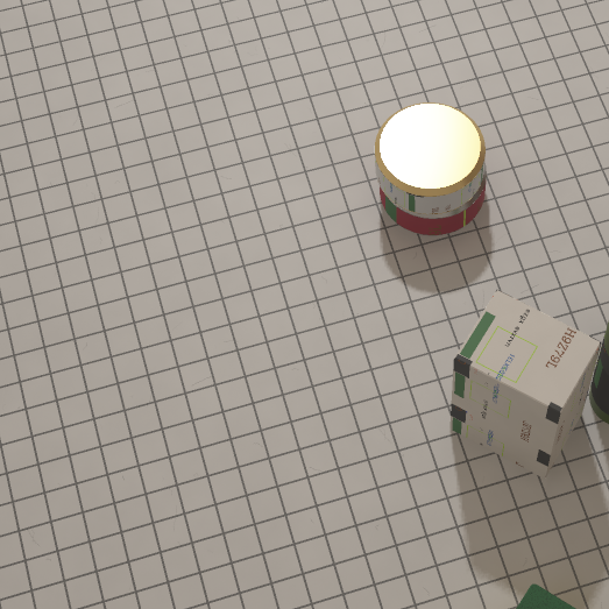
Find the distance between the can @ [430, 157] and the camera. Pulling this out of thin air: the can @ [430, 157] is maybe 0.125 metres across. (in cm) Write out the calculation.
Real span ≈ 8.3 cm
Endpoints: (375, 158), (484, 158)
Apparent span = 484 − 375 = 109 px
Focal length ≈ 1420 px
Distance = focal length × real span ÷ apparent span = 1420 × 8.3 ÷ 109 = 108.1 cm
